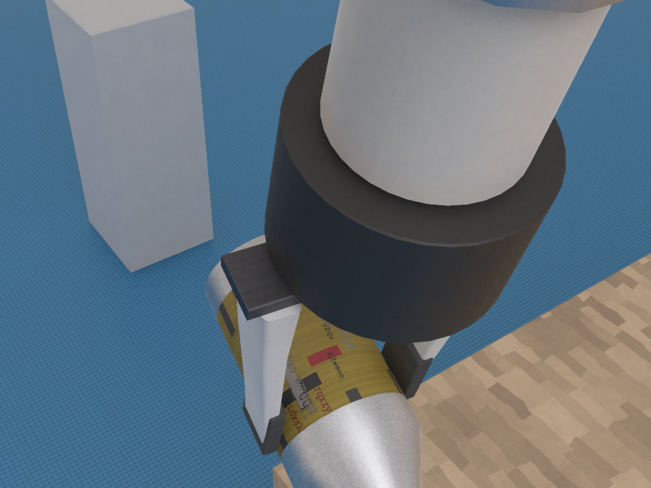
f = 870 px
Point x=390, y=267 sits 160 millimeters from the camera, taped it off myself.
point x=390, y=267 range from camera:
160 millimeters.
